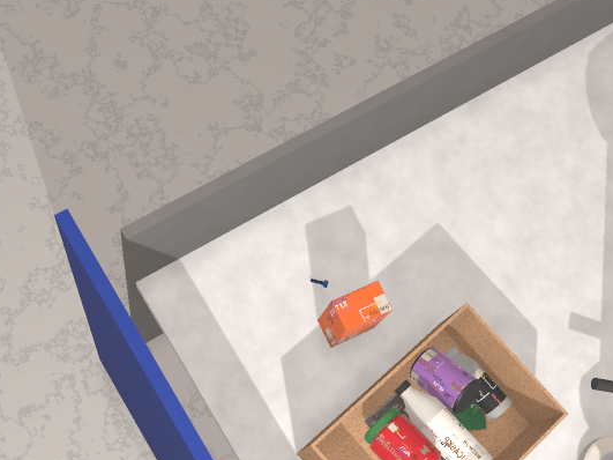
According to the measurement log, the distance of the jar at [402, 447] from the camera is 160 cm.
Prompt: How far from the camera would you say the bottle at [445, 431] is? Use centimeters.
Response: 166 cm

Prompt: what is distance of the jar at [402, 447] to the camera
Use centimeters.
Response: 160 cm

